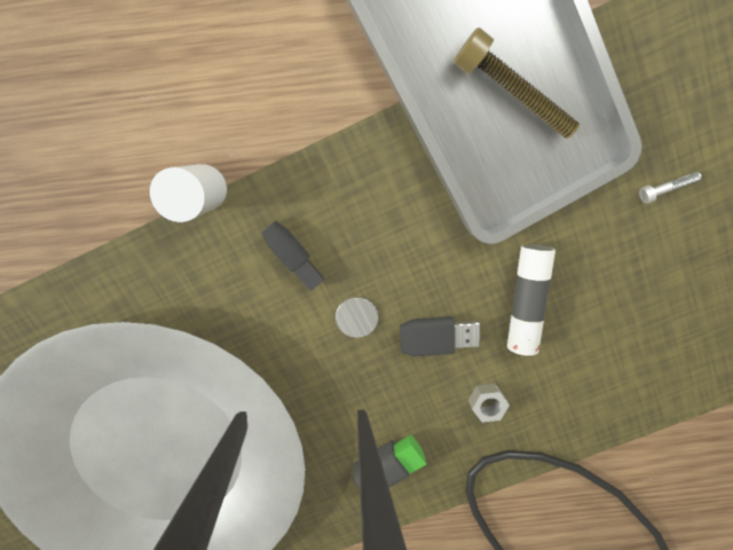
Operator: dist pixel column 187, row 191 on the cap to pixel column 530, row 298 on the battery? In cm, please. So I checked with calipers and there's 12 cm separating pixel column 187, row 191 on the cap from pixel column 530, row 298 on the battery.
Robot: 12 cm.
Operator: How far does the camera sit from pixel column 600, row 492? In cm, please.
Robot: Around 19.7 cm.
